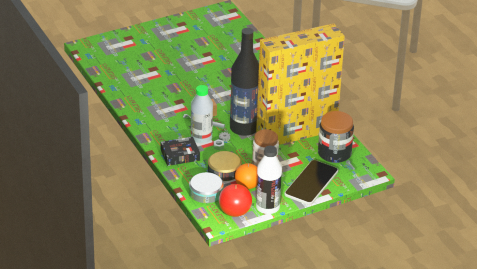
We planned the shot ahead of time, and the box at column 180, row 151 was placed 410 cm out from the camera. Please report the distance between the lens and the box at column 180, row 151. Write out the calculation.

Distance from the camera ≈ 410.0 cm, as given
So the depth is 410.0 cm.
